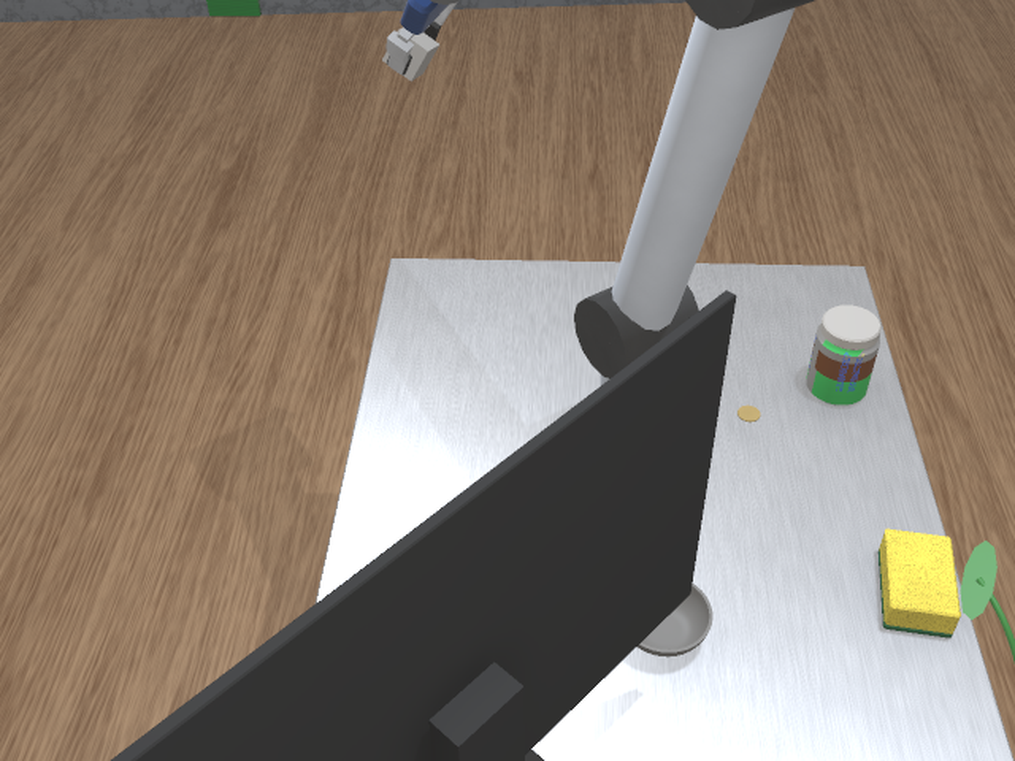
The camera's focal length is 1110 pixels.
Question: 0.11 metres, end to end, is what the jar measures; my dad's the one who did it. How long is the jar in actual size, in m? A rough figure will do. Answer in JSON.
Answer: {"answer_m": 0.11}

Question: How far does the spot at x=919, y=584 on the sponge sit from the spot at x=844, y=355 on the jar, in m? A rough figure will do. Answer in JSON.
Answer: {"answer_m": 0.27}

